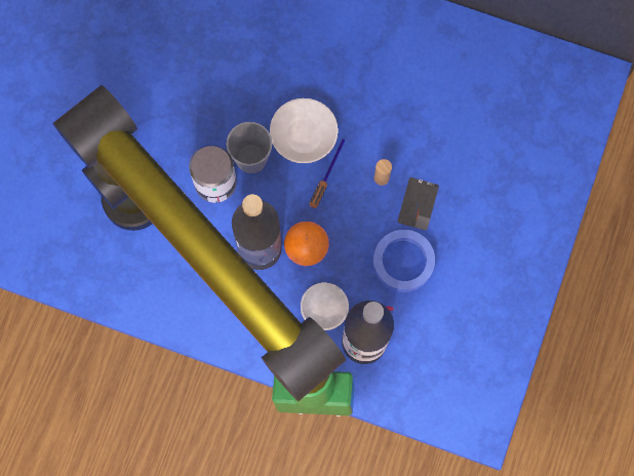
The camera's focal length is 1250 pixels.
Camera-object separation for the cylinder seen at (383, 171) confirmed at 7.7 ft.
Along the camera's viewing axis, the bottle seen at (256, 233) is 7.1 ft out.
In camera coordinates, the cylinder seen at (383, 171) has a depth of 7.7 ft.
